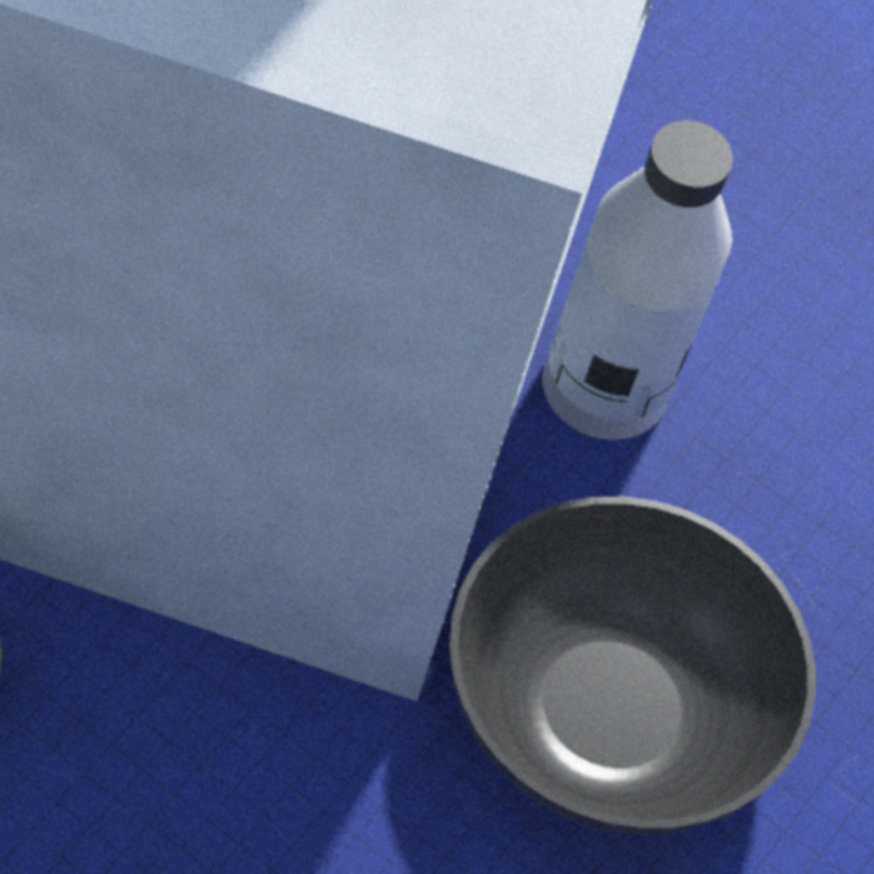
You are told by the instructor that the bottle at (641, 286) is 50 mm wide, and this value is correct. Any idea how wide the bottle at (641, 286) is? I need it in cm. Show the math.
Physical size = 5.0 cm (given)
There's nothing to calculate: the width is 5.0 cm.
